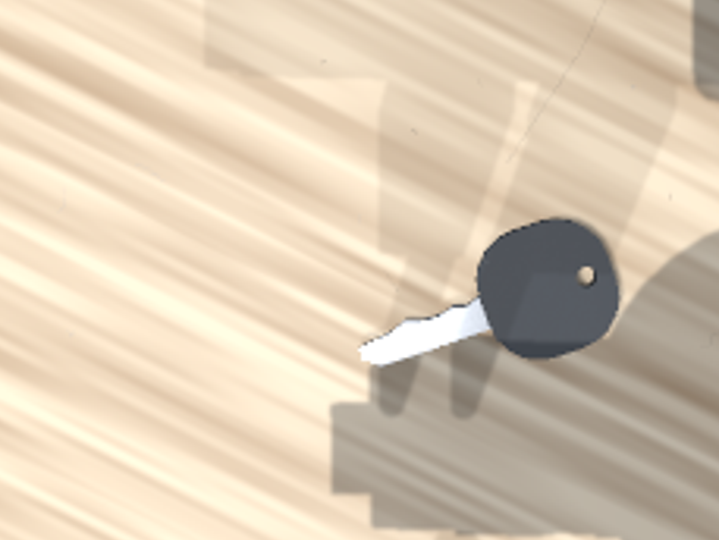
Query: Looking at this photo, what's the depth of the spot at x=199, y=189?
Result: I'd estimate 6.3 inches.
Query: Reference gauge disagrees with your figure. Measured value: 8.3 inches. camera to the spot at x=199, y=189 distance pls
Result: According to the information above, 8.3 inches.
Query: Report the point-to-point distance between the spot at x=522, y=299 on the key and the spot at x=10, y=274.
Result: Straight line: 5.5 inches.
